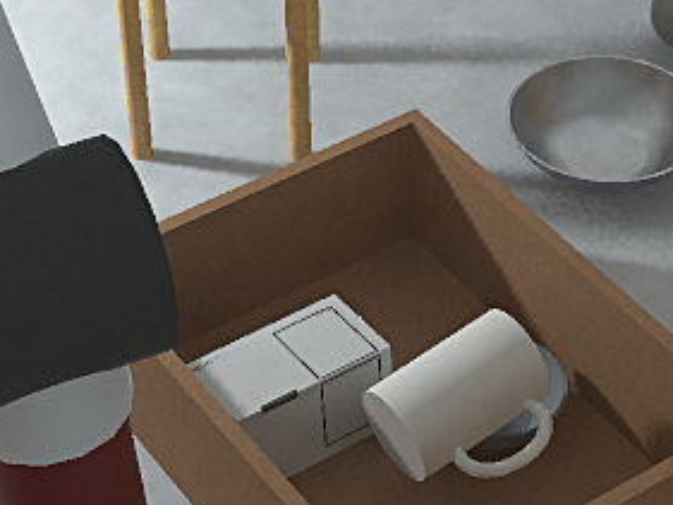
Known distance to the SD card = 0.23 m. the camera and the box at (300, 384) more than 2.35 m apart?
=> No
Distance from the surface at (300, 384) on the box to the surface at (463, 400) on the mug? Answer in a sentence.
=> The surface at (463, 400) on the mug and the surface at (300, 384) on the box are 0.12 m apart.
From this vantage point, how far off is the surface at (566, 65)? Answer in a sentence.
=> The depth of the surface at (566, 65) is 1.88 m.
